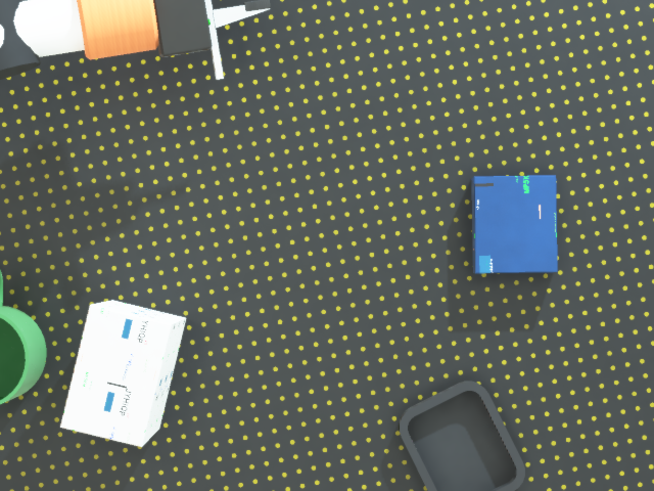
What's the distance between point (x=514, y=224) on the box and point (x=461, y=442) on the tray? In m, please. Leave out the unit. 0.19
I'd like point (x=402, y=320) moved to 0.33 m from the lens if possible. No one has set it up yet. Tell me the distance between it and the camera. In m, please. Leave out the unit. 1.85
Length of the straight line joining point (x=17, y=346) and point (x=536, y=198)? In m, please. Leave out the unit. 0.46
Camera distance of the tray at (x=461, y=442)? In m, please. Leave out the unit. 1.85
